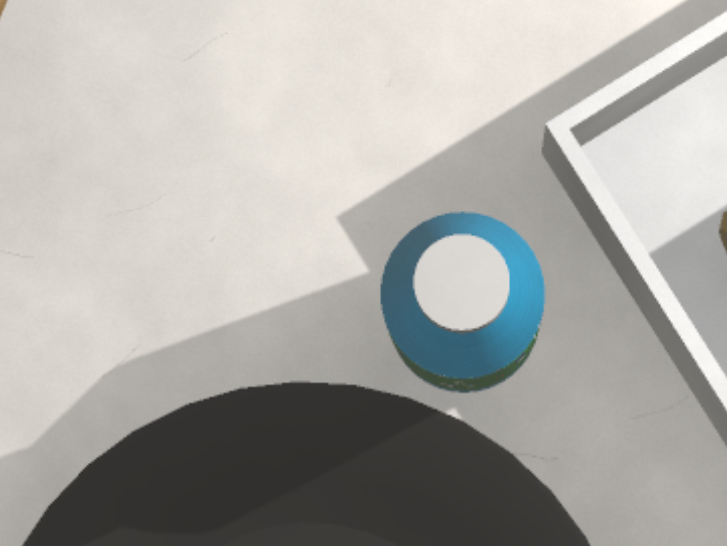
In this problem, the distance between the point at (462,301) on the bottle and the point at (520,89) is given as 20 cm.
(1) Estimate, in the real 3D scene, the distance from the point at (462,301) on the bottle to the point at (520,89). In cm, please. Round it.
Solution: 20 cm
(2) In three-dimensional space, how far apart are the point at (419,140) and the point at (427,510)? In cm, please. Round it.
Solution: 16 cm
